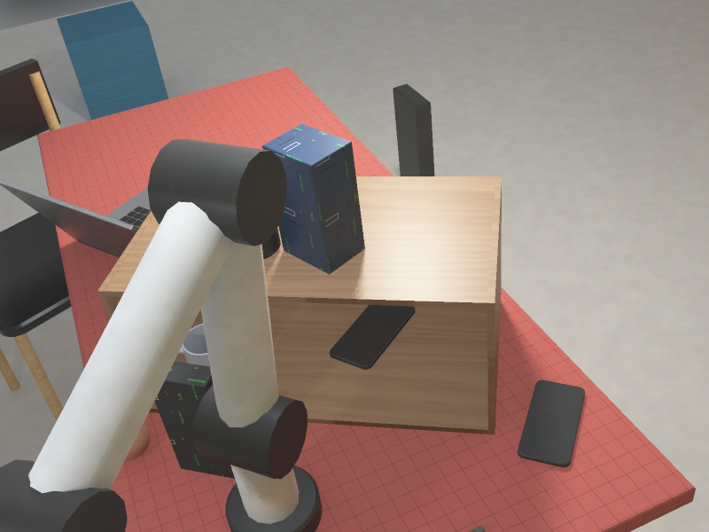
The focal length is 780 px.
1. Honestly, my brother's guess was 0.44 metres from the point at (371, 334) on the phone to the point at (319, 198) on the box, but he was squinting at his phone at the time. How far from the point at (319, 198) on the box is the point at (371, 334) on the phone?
~0.358 metres
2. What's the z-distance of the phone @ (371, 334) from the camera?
Around 1.233 metres.
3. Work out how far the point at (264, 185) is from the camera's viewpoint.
It's about 0.737 metres away.
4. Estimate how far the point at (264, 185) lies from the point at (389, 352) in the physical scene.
Roughly 0.535 metres in a straight line.
